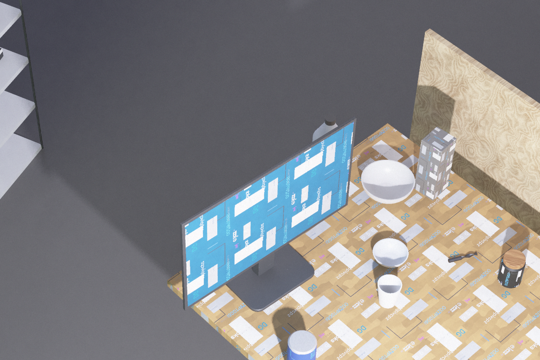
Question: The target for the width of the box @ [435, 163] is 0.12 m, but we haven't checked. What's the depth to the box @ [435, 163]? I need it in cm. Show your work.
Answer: Actual size ~ 9.5 cm
Edges: (418, 160), (451, 166)
Size in the image = sqrt((451 - 418)**2 + (166 - 160)**2) = 34 px
Focal length ~ 1380 px
Distance from the camera = focal length * actual size / size in the image = 1380 * 9.5 / 34 = 385.6 cm
